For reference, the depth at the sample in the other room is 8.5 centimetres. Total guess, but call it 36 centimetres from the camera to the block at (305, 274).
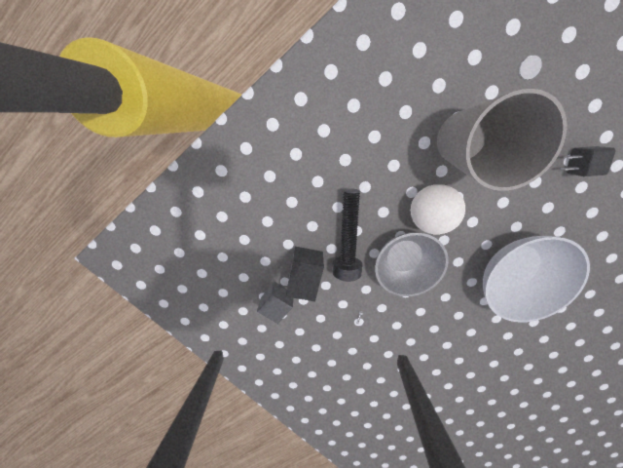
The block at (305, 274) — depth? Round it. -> around 33 centimetres
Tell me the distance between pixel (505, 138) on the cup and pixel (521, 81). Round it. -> around 7 centimetres
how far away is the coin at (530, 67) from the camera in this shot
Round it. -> around 28 centimetres
